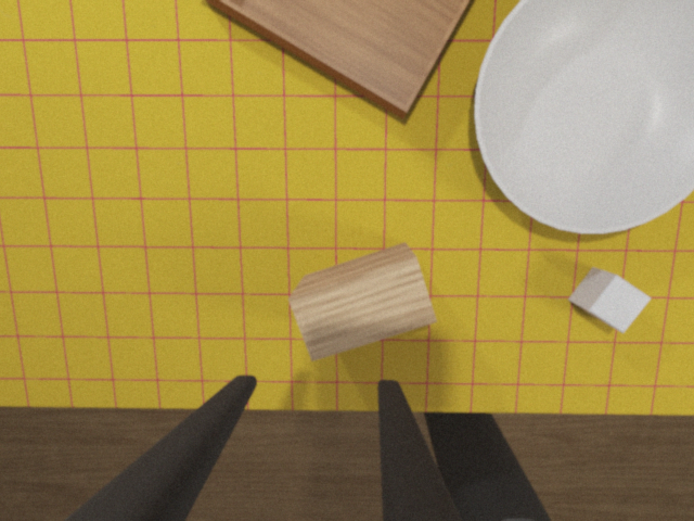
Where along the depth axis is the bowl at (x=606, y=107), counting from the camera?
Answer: 28.5 centimetres
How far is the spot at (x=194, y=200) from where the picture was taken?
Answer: 31.6 centimetres
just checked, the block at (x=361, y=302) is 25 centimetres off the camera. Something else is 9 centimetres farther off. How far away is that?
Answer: 34 centimetres
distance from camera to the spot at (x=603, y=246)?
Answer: 30.3 centimetres
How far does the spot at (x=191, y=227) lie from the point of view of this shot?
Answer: 31.5 centimetres
